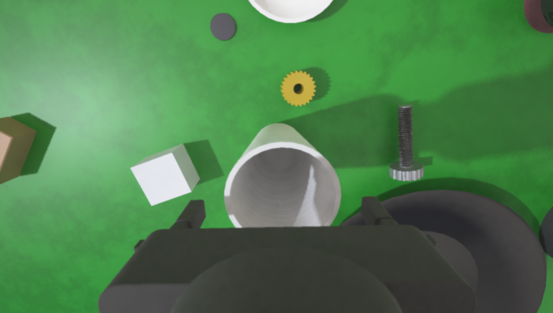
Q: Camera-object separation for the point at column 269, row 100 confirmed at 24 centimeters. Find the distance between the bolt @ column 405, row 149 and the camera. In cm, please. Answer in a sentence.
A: The bolt @ column 405, row 149 sits 24 centimeters from the camera.
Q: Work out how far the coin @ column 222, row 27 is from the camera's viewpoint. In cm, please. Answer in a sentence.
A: The coin @ column 222, row 27 sits 22 centimeters from the camera.
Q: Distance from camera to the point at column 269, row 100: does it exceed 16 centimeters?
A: Yes
